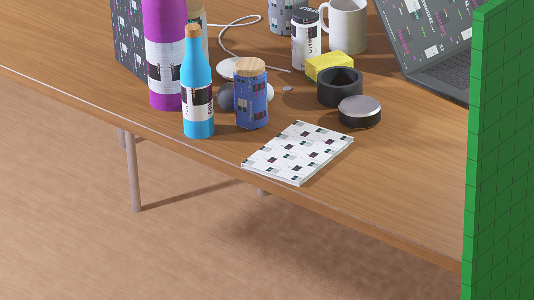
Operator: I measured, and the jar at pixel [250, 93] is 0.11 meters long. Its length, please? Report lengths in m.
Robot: 0.11 meters.
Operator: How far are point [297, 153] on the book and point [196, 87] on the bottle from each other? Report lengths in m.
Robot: 0.18 meters.
